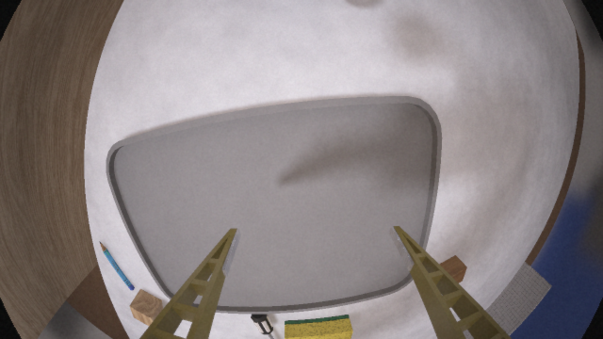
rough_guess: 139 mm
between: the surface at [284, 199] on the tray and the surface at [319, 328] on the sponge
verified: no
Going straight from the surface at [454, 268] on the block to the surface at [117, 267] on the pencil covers 455 mm.
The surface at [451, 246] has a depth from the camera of 198 mm.
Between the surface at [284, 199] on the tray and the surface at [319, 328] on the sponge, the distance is 185 mm.
